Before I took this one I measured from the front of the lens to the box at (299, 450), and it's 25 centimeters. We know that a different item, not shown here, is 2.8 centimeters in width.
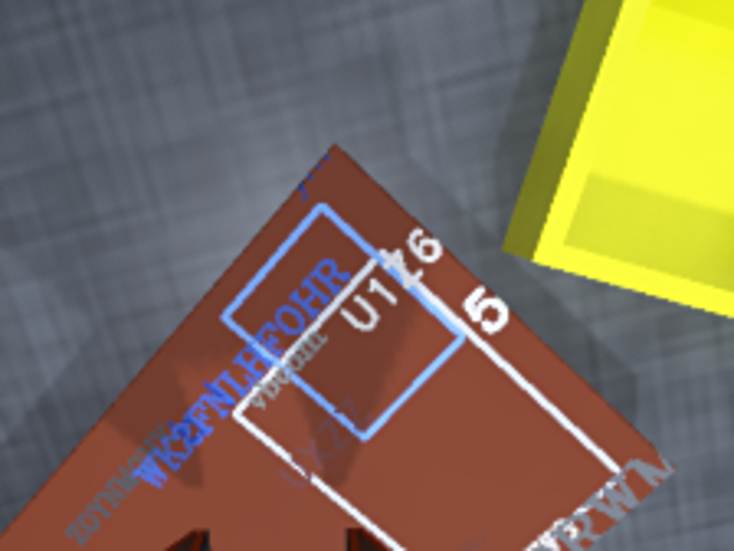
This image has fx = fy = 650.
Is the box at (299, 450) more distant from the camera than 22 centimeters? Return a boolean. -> True
